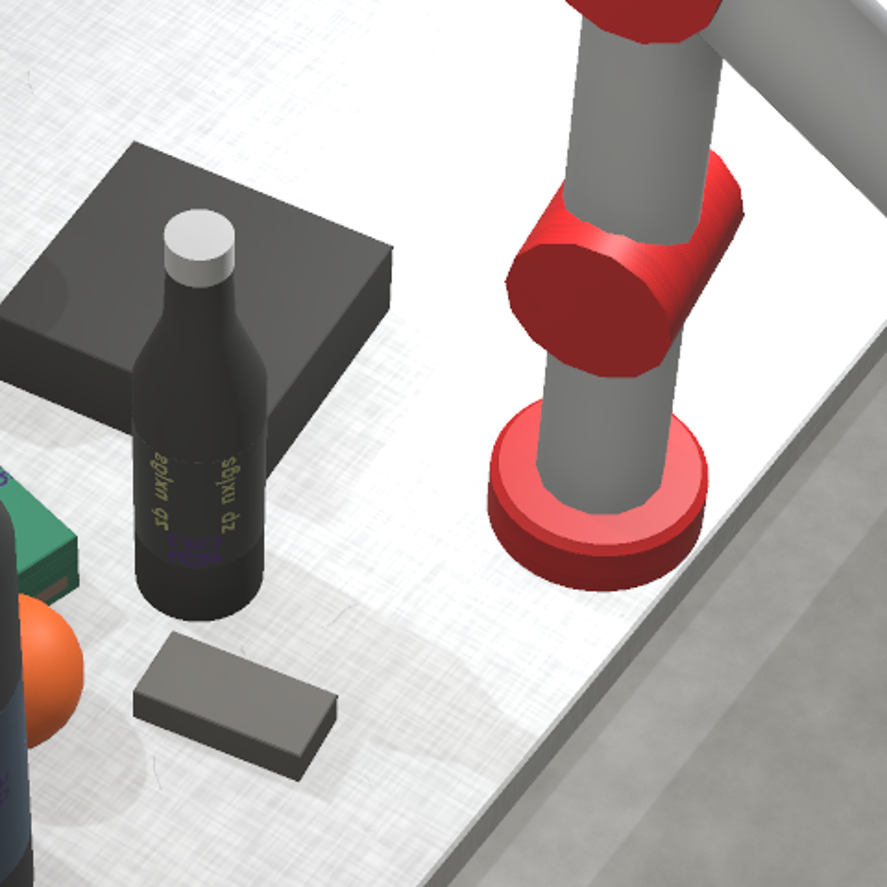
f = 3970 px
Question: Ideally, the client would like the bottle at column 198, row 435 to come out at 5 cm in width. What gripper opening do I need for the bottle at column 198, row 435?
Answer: Probably around 6 cm.

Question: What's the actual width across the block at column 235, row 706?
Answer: Probably around 4 cm.

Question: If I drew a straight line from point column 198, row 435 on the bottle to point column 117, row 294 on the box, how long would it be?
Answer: 19 cm or so.

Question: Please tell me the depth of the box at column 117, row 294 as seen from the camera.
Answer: It's about 191 cm away.

